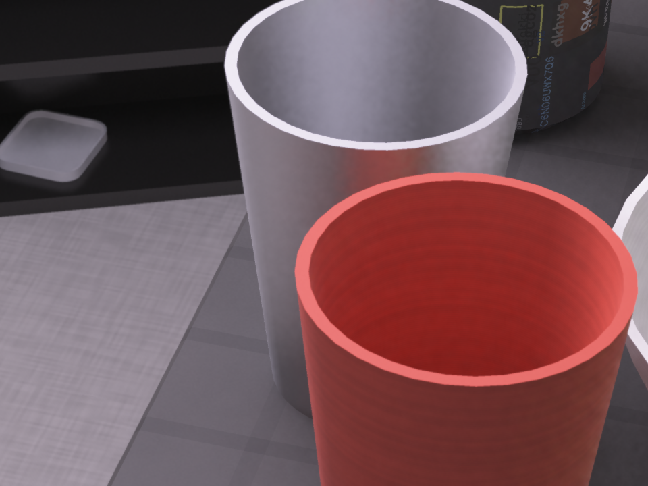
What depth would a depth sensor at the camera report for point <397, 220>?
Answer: Roughly 49.9cm.
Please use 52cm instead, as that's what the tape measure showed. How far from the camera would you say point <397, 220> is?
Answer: 52cm.
